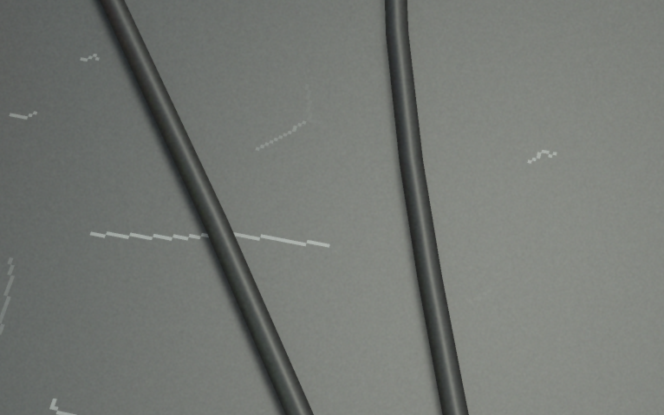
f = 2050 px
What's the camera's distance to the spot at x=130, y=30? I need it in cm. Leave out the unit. 36.7
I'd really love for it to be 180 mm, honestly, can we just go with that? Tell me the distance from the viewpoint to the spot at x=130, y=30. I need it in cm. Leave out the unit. 36.7
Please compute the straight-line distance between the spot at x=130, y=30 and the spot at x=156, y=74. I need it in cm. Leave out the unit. 1.1
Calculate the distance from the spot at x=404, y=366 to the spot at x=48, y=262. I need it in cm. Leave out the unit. 6.3
